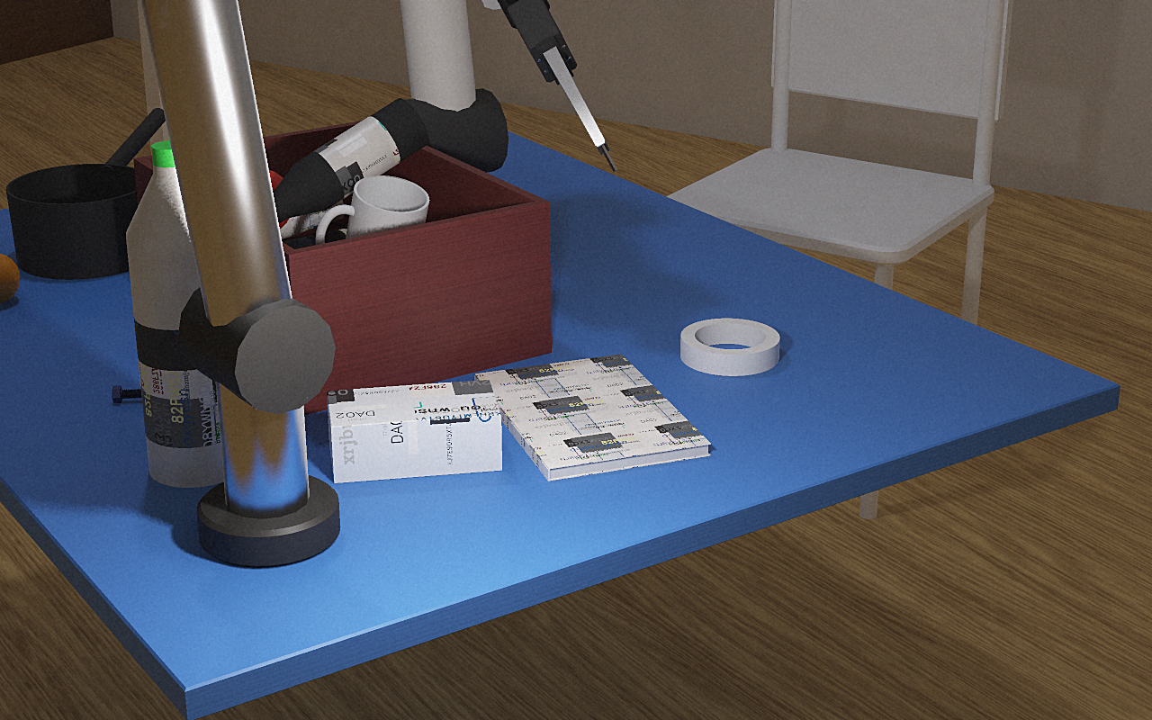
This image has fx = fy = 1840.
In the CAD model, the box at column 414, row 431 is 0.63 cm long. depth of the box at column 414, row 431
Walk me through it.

0.63 cm can't be right, so I'll go by the picture.
Actual size: about 15.6 cm
Edges: (330, 437), (500, 425)
Apparent size = sqrt((500 - 330)^2 + (437 - 425)^2) = 170 px
Depth = focal length * actual size / apparent size = 1840 * 15.6 / 170 = 168.8 cm
